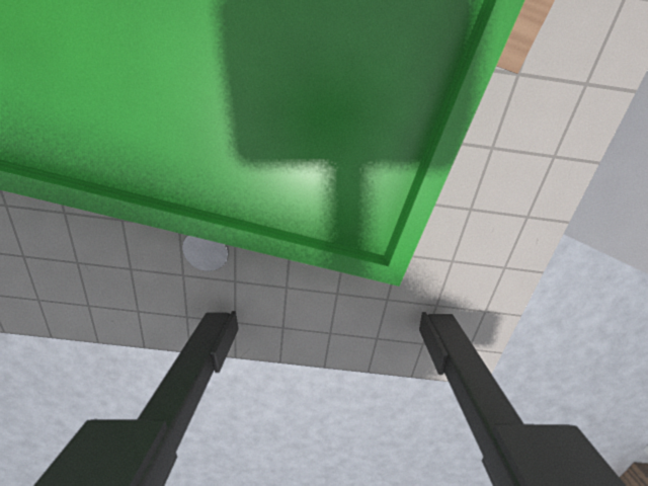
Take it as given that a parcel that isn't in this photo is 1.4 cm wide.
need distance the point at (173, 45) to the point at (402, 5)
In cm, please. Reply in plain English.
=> The Euclidean distance from the point at (173, 45) to the point at (402, 5) measures 6.9 cm.
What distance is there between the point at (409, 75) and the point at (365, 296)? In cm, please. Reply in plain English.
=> The vector from the point at (409, 75) to the point at (365, 296) has a length of 8.5 cm.
